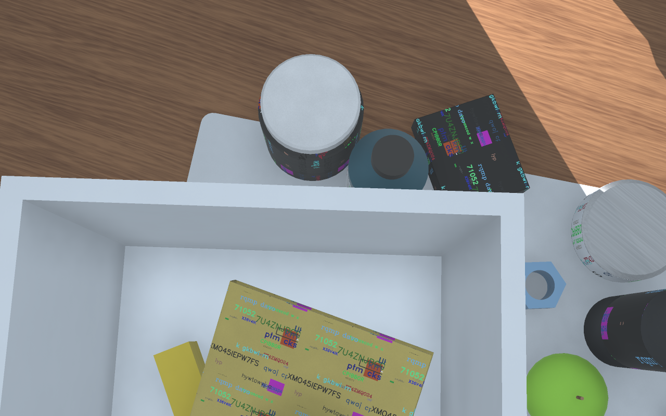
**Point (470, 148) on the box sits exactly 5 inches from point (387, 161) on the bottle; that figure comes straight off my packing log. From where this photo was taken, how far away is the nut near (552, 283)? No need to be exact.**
The camera is 23 inches from the nut near (552, 283).

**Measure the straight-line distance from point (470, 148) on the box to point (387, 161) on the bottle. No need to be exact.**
I'll go with the given 5 inches.

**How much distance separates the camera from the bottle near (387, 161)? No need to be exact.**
The depth is 20 inches.

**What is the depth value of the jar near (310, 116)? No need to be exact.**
21 inches.

